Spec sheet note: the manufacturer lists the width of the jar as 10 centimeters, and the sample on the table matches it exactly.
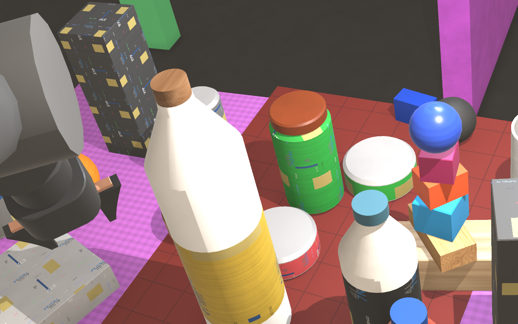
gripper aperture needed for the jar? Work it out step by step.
Physical span = 10.0 cm (your figure)
No estimate is needed, so the answer is 10.0 cm.
